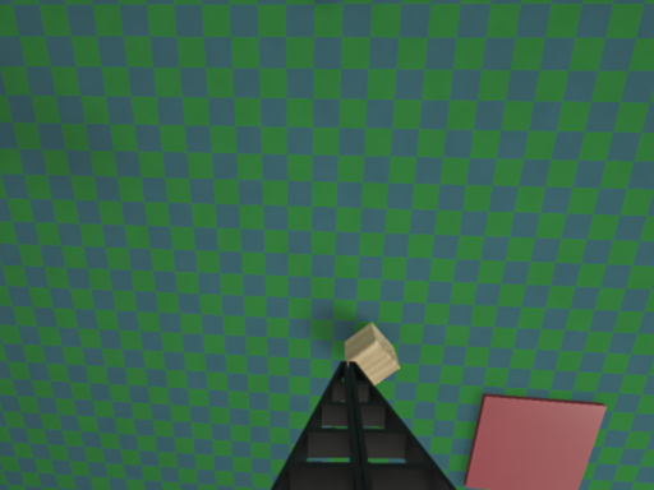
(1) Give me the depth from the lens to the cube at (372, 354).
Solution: Estimated at 20.8 cm.
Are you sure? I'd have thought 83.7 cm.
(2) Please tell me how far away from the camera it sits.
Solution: That's 20.8 cm.
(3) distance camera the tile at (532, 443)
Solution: 25.2 cm from the camera.
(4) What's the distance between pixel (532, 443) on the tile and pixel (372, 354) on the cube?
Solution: Roughly 19.5 cm in a straight line.
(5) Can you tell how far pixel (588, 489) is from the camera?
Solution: Somewhere near 26.6 cm.
